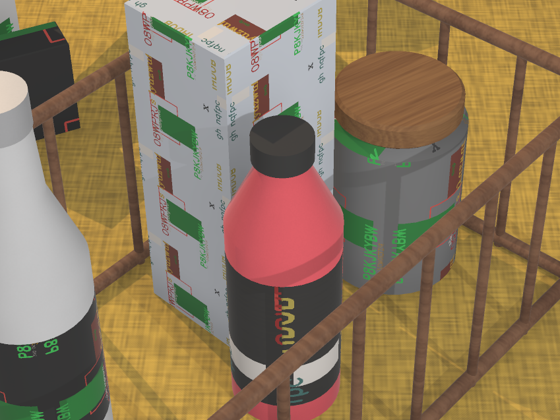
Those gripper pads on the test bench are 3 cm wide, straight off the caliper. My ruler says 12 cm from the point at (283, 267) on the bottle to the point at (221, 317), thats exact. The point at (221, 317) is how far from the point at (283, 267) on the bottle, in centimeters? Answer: 12 cm.
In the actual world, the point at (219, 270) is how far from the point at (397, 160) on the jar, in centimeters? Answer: 11.3 cm.
